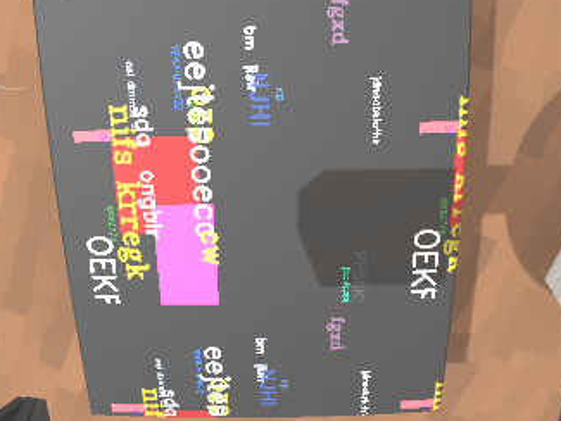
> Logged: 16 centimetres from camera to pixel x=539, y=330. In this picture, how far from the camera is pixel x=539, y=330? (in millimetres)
160 millimeters
